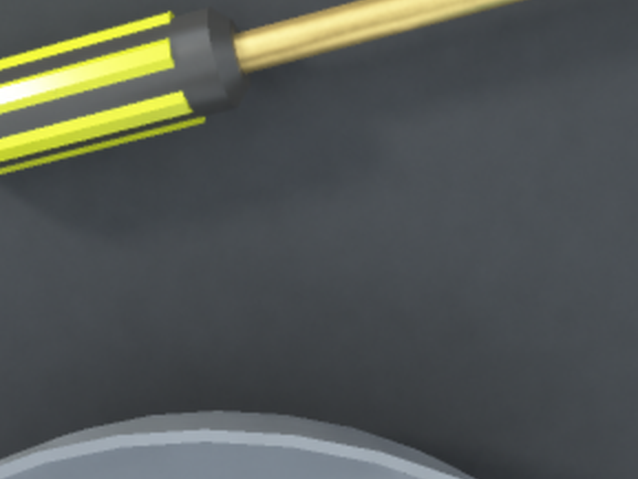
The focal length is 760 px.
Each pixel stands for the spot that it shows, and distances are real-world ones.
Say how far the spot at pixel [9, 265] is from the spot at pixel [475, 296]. 10.5 cm.
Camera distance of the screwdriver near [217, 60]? 12.6 cm.
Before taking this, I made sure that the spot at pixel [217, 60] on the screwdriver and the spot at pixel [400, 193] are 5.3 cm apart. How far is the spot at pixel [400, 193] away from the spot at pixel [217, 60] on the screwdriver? 5.3 cm.
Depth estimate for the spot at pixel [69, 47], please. 13.1 cm.
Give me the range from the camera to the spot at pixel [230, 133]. 15.3 cm.
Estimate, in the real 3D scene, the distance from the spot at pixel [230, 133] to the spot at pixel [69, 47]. 3.6 cm.
